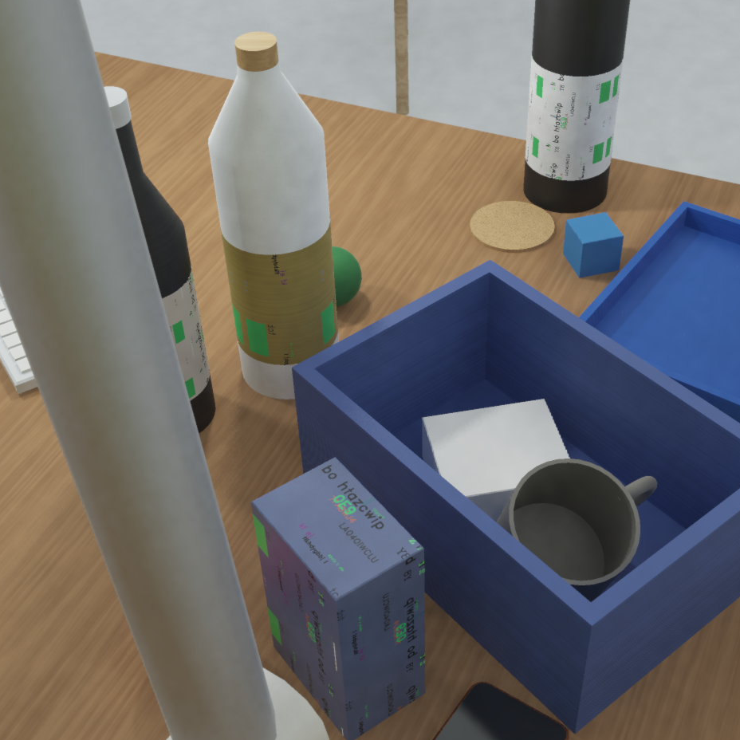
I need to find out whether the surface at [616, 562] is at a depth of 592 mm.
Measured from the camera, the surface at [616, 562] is 789 mm away.
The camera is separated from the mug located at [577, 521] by 837 mm.
